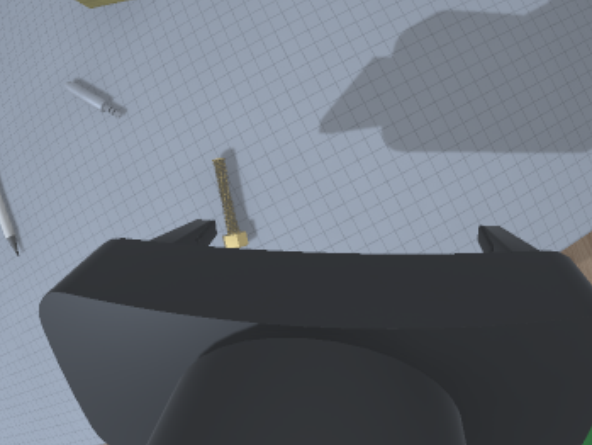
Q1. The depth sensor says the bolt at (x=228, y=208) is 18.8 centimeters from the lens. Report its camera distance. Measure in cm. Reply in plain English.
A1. It's 18.8 centimeters, as stated.

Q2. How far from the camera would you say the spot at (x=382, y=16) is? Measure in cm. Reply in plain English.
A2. Depth: 17.1 centimeters.

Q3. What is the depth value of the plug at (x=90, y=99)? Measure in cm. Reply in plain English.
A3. Depth: 19.5 centimeters.

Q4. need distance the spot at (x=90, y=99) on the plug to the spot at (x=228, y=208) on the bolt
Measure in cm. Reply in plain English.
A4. I get 9.3 centimeters.

